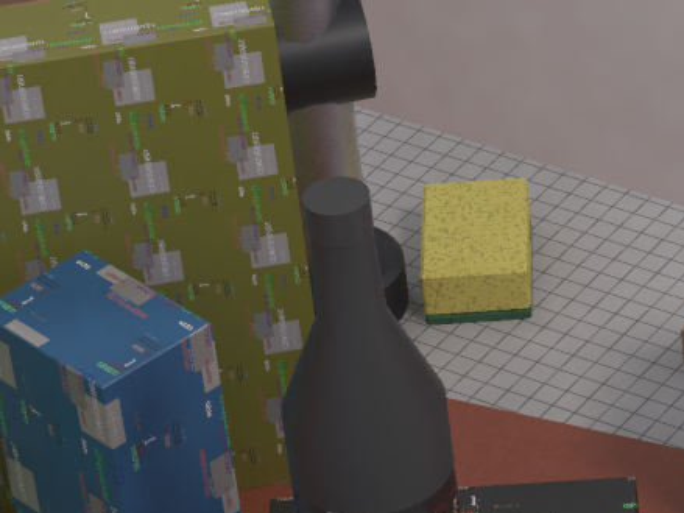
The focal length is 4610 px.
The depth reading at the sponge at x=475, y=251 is 246 centimetres.
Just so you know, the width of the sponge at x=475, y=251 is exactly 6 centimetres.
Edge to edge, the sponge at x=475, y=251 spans 6 centimetres.
